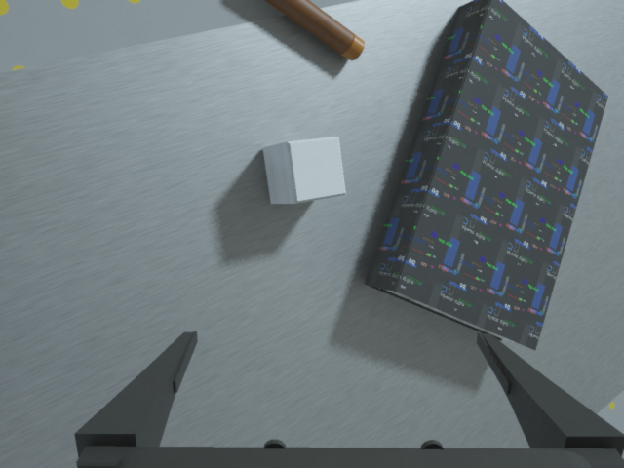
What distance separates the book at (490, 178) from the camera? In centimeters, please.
38.7 cm.
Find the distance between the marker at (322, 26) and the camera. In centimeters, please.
33.4 cm.
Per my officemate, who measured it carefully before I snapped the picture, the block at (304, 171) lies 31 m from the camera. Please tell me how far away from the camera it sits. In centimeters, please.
About 30.8 cm, going by the photo. Is 31 m a typo?
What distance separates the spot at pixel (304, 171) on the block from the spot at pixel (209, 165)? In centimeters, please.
5.9 cm.
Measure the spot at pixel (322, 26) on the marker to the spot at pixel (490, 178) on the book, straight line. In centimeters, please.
16.4 cm.
